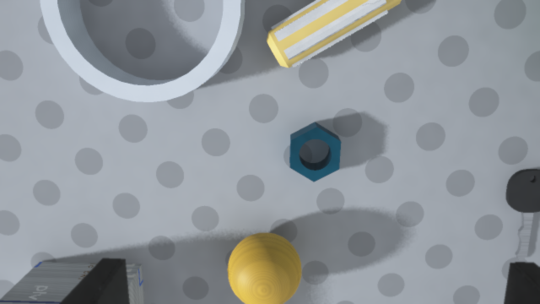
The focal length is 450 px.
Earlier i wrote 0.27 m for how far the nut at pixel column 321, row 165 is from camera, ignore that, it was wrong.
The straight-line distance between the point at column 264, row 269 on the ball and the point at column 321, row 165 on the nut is 0.06 m.
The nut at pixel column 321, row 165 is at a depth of 0.24 m.
